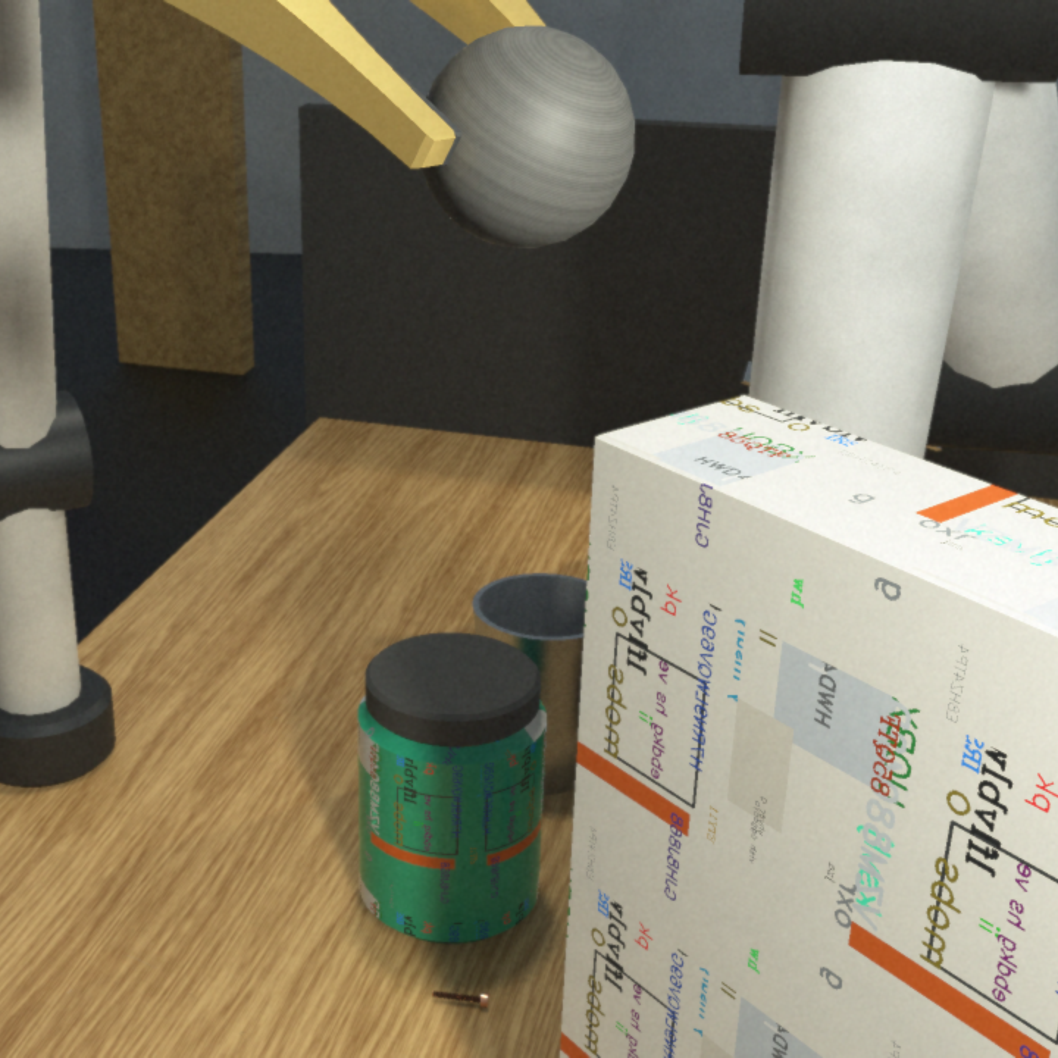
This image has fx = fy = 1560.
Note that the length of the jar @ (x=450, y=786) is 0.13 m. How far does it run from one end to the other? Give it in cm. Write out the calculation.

Real span = 13.0 cm (your figure)
Answer: 13.0 cm
